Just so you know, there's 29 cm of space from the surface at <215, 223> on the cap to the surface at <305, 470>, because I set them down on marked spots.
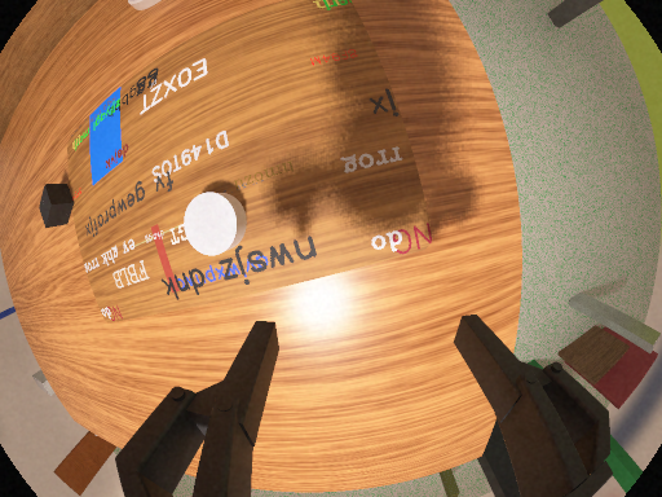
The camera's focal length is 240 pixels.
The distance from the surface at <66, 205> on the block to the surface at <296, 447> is 35 cm.
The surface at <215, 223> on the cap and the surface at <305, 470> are 29 cm apart.
